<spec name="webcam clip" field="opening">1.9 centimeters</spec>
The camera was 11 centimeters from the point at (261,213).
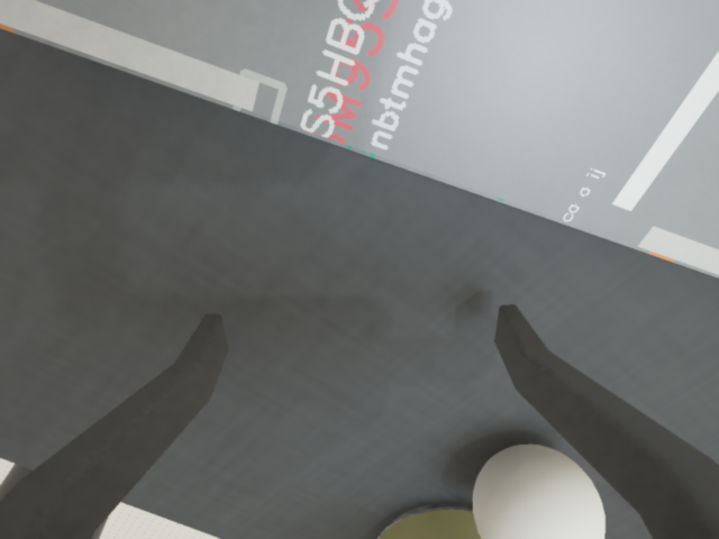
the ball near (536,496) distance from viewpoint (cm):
13
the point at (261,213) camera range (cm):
11
